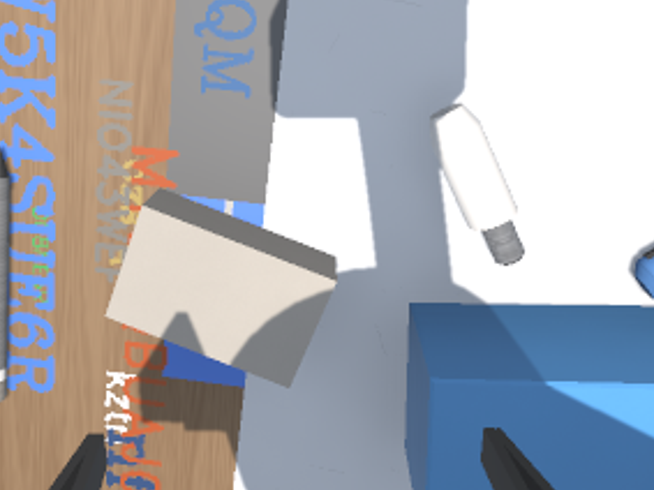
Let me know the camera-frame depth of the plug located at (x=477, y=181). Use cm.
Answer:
18.7
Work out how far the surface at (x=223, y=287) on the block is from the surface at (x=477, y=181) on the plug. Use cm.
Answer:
7.7
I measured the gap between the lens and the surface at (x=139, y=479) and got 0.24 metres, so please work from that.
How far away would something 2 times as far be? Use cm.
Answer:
48
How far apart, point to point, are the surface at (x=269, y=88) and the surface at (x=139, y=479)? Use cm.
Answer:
14.7
